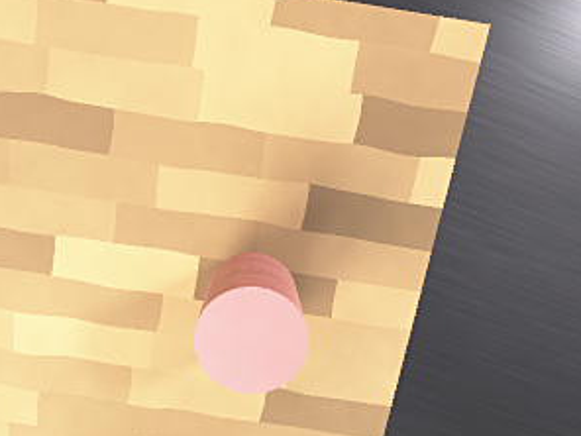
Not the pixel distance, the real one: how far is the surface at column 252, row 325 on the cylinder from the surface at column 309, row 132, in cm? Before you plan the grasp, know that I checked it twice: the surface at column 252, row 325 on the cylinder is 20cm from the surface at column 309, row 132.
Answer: 20cm
